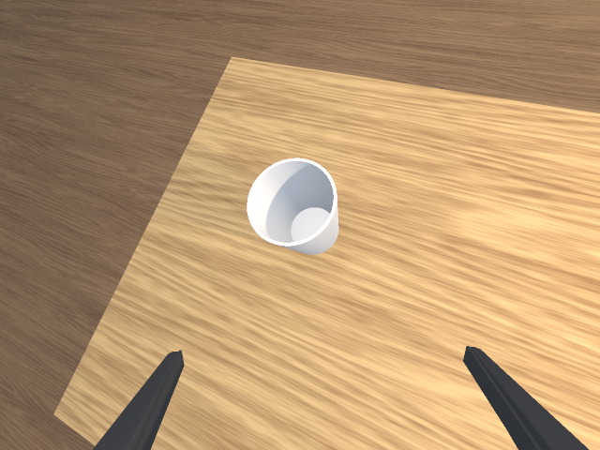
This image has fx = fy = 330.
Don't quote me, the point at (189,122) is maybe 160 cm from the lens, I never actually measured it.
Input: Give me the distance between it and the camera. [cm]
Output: 132.3 cm.
